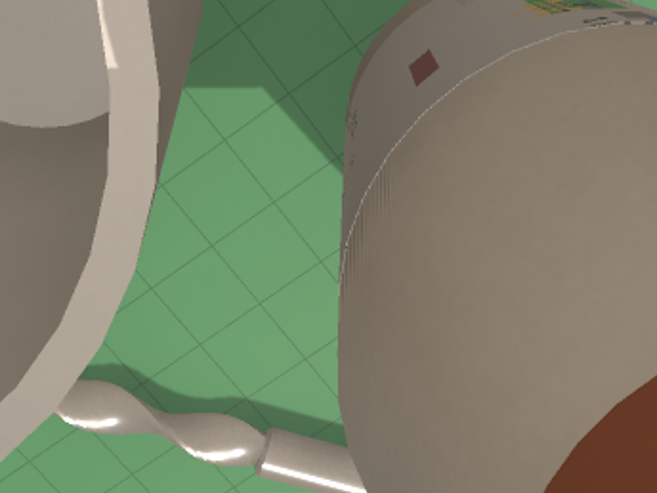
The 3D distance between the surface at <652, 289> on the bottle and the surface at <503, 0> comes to 2.2 in.
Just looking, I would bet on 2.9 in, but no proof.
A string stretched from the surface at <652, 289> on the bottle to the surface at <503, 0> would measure 2.2 in.
